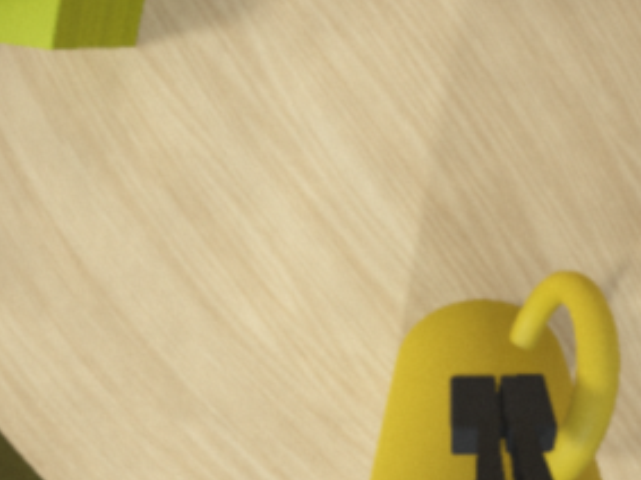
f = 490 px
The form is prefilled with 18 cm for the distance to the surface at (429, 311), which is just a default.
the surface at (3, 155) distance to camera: 22.2 cm
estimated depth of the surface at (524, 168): 15.7 cm
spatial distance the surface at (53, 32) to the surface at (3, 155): 11.8 cm
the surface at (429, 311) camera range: 18.5 cm
